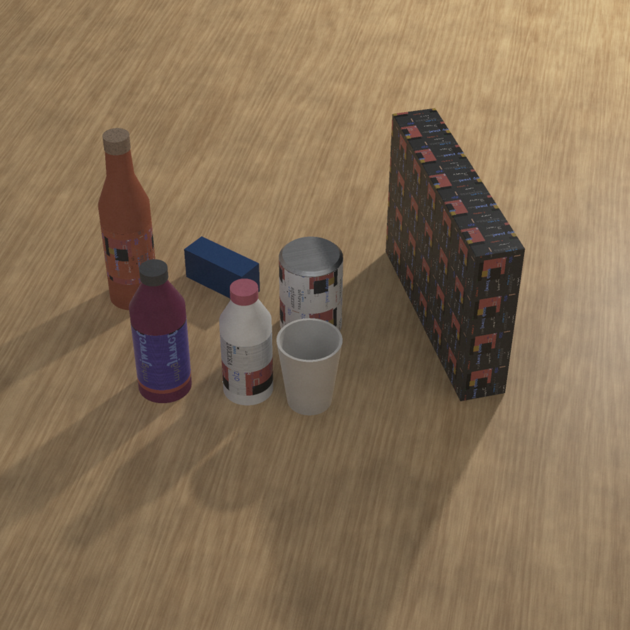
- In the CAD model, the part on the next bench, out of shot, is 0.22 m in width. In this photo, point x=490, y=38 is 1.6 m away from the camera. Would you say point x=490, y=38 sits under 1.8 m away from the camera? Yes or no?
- yes
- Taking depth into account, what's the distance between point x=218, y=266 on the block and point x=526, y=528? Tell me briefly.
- It comes to 0.4 m.
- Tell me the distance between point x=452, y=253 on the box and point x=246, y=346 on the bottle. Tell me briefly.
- It comes to 0.2 m.
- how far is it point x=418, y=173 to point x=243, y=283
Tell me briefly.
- 0.2 m
